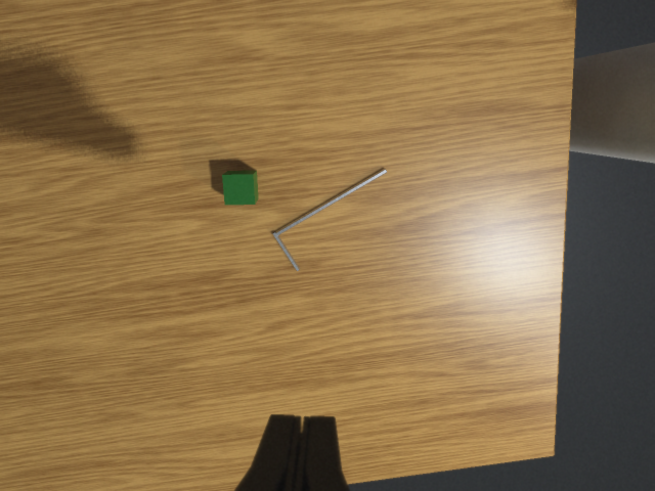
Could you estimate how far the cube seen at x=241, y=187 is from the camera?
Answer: about 246 millimeters
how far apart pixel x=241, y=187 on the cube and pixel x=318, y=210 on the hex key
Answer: about 52 millimeters
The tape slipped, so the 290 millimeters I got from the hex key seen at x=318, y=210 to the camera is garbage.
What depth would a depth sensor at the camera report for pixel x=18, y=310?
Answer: about 282 millimeters
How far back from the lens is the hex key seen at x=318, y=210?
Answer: about 267 millimeters
